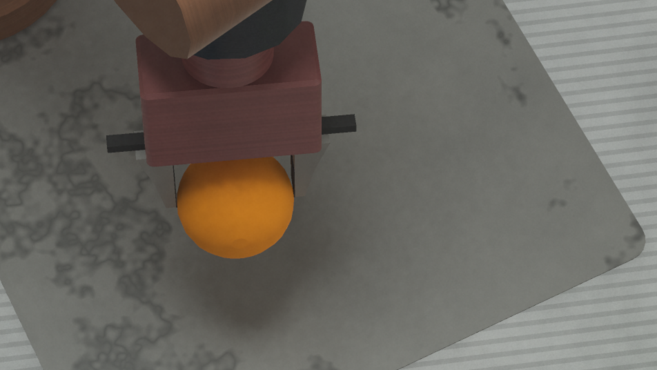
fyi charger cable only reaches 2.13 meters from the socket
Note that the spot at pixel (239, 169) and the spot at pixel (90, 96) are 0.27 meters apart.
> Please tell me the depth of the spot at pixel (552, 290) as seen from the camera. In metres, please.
1.76 meters
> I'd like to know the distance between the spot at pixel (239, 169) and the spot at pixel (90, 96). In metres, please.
0.27 meters
